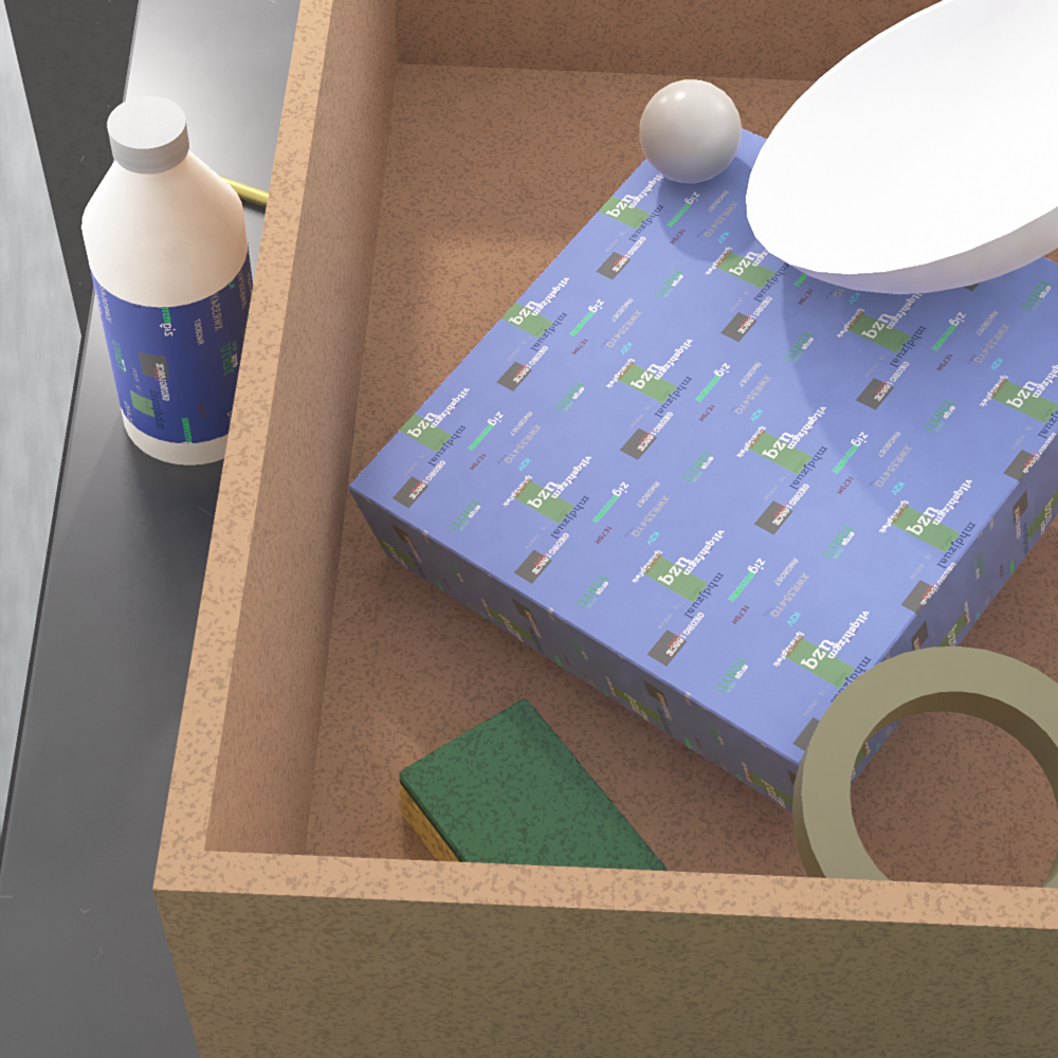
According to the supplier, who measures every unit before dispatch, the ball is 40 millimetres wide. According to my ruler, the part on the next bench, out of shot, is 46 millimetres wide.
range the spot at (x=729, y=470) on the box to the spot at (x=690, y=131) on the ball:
142 millimetres
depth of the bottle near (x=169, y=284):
753 millimetres
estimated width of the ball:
40 millimetres
